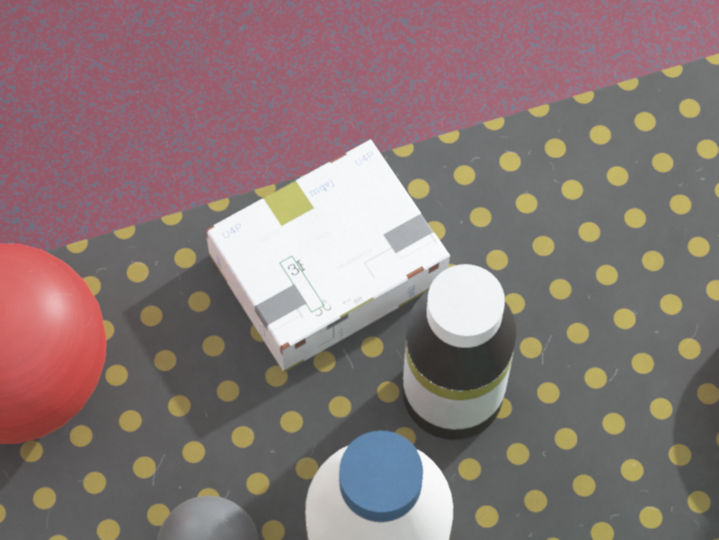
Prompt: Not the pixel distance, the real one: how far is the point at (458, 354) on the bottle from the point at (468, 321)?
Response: approx. 2 centimetres

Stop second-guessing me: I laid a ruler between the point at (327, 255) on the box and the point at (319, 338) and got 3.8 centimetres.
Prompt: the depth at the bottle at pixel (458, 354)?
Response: approx. 85 centimetres

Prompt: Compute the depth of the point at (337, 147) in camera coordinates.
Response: approx. 178.8 centimetres

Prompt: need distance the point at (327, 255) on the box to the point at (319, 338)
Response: 3.8 centimetres

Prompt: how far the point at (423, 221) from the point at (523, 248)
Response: approx. 5.6 centimetres

